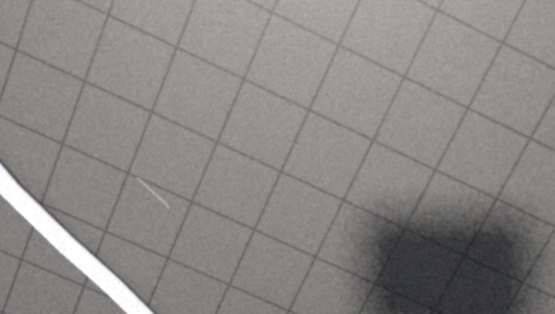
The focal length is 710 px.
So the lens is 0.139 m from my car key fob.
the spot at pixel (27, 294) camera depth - 0.189 m
